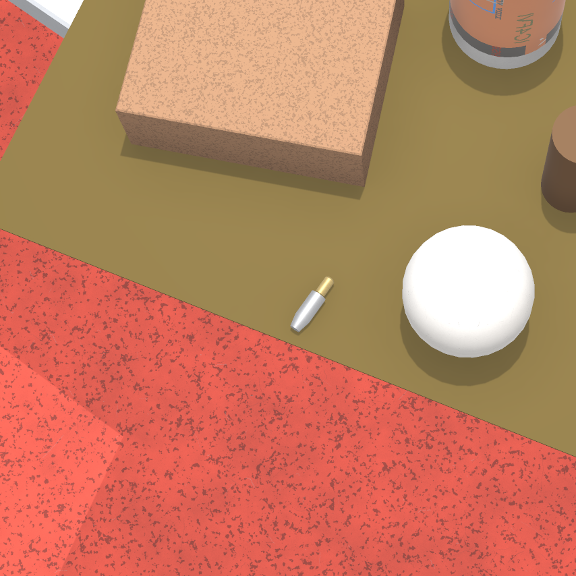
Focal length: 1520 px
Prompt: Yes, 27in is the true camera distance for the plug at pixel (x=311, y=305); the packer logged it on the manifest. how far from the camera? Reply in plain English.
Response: The plug at pixel (x=311, y=305) has a depth from the camera of 27in.

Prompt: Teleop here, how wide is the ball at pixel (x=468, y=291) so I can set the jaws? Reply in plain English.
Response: The physical width of the ball at pixel (x=468, y=291) comes out to 2.2in.

